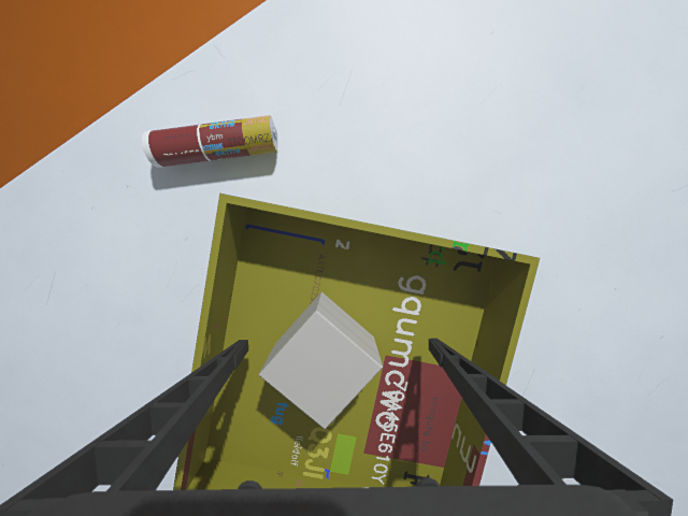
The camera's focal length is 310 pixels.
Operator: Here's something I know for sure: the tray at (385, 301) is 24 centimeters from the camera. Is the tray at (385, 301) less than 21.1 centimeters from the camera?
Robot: No
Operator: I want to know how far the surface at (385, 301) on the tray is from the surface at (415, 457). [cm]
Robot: 13.1 centimeters
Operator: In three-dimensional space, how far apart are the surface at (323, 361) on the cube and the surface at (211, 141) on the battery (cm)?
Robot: 15.9 centimeters
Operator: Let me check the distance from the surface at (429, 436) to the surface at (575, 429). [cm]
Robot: 12.1 centimeters
